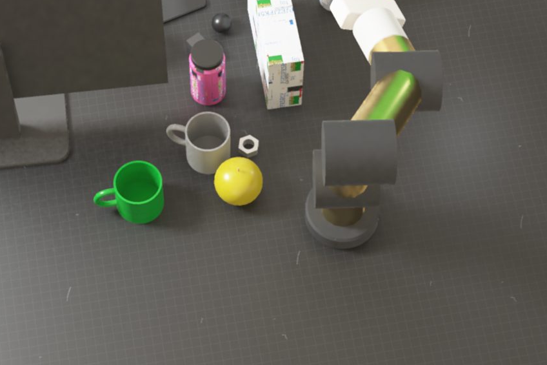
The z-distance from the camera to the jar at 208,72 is 288 centimeters.
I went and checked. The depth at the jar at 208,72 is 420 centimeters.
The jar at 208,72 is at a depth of 420 centimeters.
